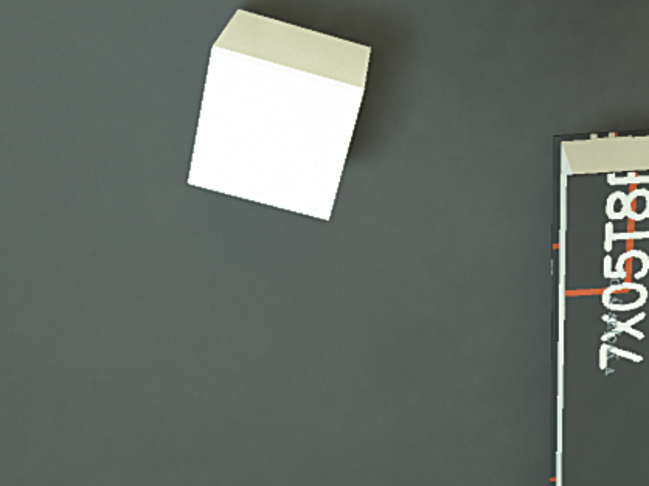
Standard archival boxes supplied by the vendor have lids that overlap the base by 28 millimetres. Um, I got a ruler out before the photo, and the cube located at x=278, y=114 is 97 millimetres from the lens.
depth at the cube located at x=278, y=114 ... 97 millimetres
